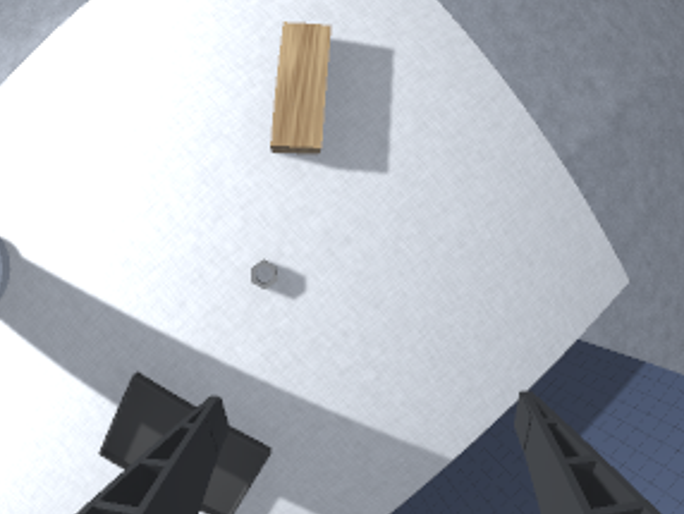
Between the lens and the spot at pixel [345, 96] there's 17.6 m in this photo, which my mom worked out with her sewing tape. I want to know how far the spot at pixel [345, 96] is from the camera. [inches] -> Roughly 17.6 in. The 17.6 m figure must have the wrong number or unit.
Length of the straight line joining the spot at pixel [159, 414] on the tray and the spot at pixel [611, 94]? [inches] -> 67.8 in.
